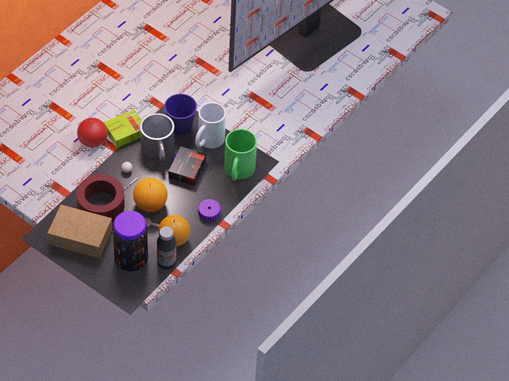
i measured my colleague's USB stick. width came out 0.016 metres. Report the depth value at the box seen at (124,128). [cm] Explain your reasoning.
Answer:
Real size ≈ 8.9 cm
Opposite edges: (108, 135), (141, 122)
Apparent size = √((141 − 108)² + (135 − 122)²) = 35 px
Focal length ≈ 1510 px
Distance from the camera = focal length × real size / apparent size = 1510 × 8.9 / 35 = 384.0 cm
